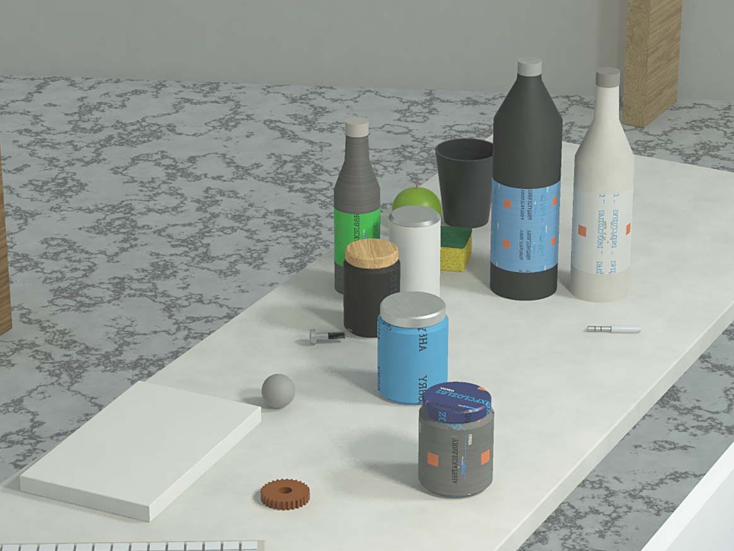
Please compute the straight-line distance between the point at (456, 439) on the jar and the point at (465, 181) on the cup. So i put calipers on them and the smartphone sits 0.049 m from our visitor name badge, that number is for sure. 0.76 m.
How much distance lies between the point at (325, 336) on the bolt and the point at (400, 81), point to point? 3.36 m.
